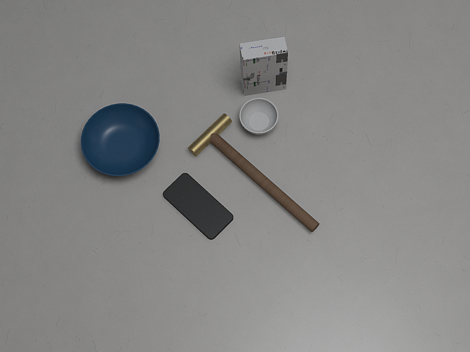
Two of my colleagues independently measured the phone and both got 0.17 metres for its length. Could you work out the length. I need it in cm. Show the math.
Actual size ≈ 17.0 cm (as stated)
There's nothing to calculate: the length is 17.0 cm.
